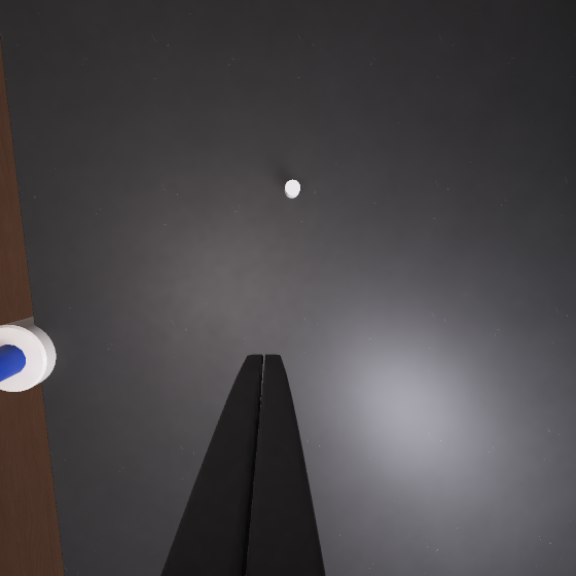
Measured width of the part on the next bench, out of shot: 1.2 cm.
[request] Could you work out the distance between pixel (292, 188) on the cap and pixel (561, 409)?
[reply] 50.8 cm
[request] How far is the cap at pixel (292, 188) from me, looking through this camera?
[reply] 40.1 cm
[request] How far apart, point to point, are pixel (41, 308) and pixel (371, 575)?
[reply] 62.2 cm
